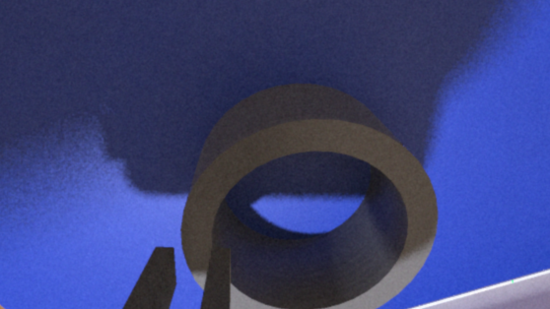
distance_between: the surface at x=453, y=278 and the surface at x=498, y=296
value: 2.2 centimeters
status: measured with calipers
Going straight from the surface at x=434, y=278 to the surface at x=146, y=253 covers 13.6 centimeters.
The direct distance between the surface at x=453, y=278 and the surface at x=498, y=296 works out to 2.2 centimeters.
